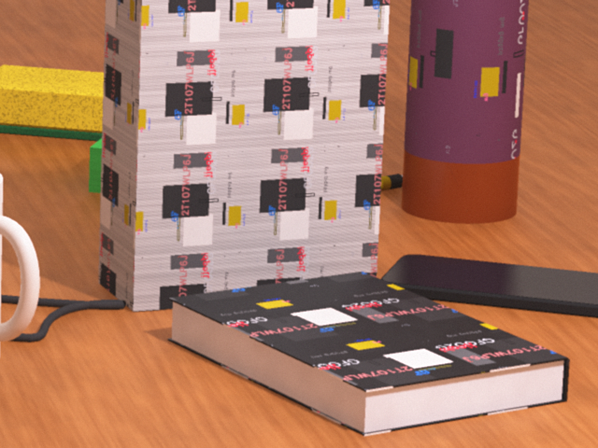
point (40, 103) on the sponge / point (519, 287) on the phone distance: 50 centimetres
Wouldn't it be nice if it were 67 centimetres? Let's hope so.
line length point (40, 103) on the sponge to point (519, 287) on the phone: 50 centimetres
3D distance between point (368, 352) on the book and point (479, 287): 21 centimetres
